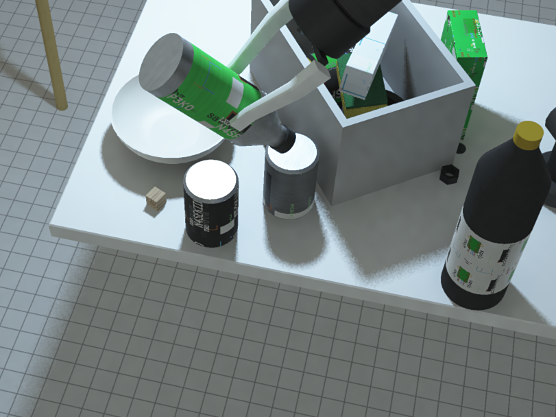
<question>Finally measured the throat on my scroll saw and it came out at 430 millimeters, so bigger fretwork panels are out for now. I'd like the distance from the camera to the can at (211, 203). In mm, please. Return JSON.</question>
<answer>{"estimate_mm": 1275}</answer>
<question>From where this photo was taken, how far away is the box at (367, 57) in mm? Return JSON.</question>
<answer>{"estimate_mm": 1328}</answer>
